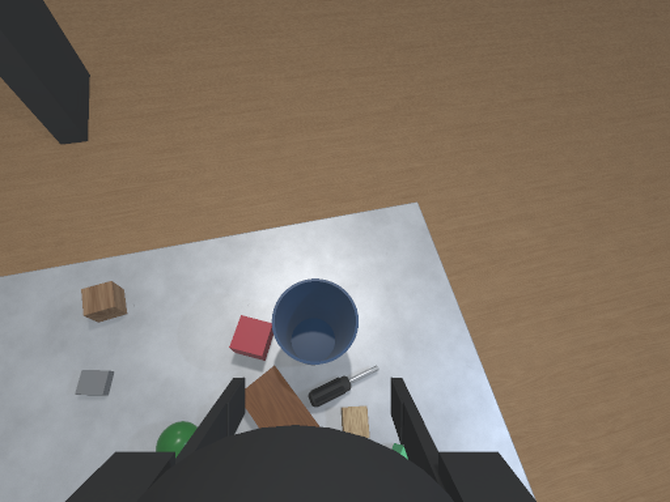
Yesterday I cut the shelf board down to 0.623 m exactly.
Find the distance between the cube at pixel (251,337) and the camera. ~0.438 m
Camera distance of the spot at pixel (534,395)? ~1.35 m
